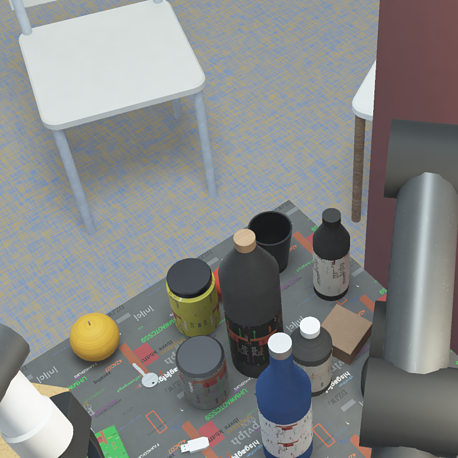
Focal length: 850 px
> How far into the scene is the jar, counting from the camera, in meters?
1.34 m
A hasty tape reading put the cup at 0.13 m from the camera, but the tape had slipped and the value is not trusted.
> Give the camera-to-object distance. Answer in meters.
1.5 m
